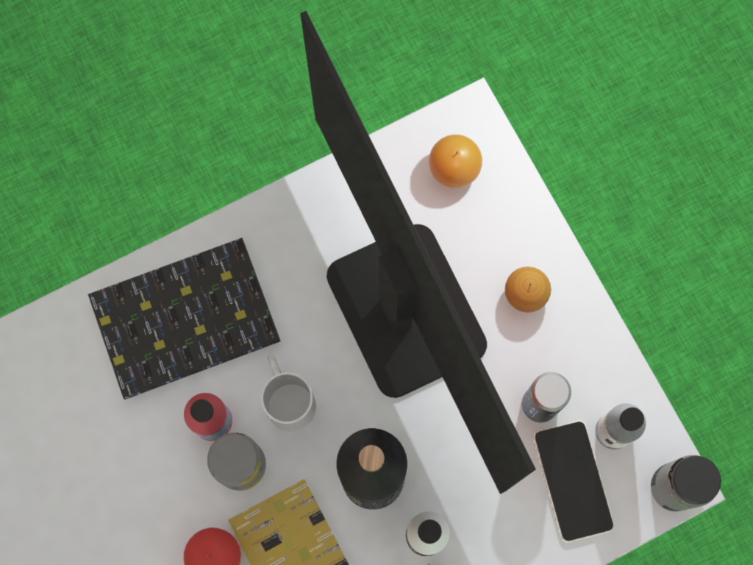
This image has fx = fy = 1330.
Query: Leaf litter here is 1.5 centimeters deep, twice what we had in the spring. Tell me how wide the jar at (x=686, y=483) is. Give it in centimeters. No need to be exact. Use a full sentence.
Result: The width of the jar at (x=686, y=483) is 6 centimeters.
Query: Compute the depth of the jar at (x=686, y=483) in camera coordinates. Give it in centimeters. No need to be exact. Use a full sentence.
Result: The z-distance from the camera to the jar at (x=686, y=483) is 172 centimeters.
